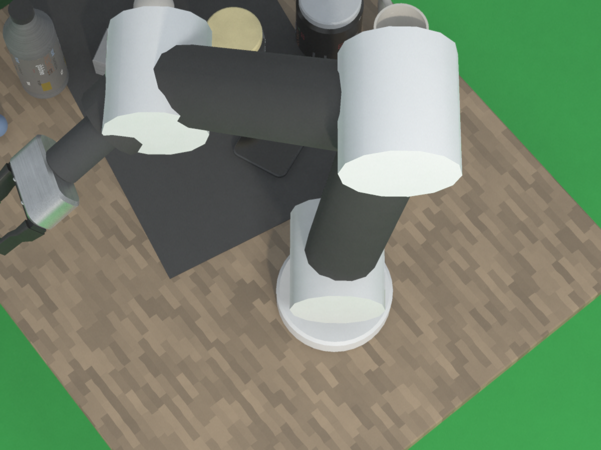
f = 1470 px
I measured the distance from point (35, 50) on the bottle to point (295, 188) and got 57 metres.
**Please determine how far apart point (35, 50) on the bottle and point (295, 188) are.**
That 57 metres doesn't fit this picture. I'd estimate 0.37 metres.

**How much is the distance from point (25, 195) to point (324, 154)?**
about 0.47 metres

